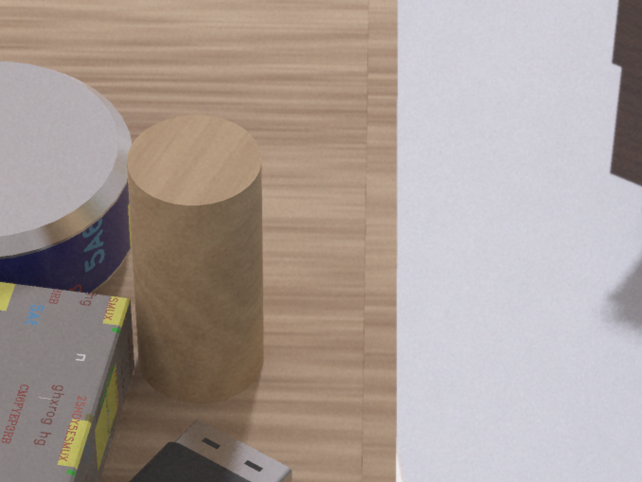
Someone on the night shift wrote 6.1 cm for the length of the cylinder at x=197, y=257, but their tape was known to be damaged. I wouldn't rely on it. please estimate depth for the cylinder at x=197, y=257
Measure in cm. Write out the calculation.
Real size ≈ 8.4 cm
Endpoints: (193, 115), (197, 402)
Size in pixels = √((197 − 193)² + (402 − 115)²) = 287 px
Focal length ≈ 2750 px
Distance = focal length × real size / size in pixels = 2750 × 8.4 / 287 = 80.5 cm
